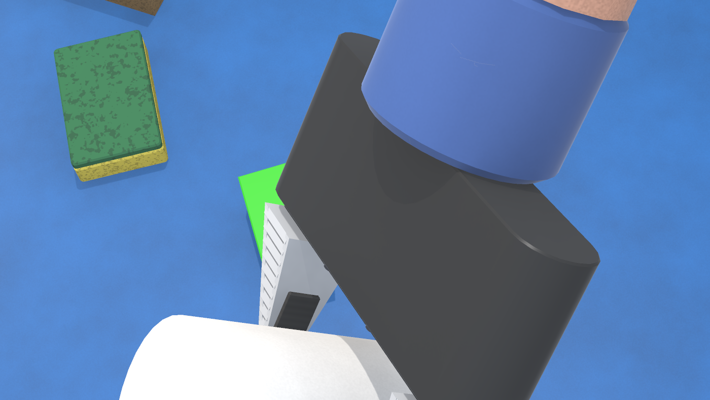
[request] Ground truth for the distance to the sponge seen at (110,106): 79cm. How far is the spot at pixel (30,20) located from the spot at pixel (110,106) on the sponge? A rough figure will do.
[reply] about 9cm
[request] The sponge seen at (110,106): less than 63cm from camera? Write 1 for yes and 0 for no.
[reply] 0
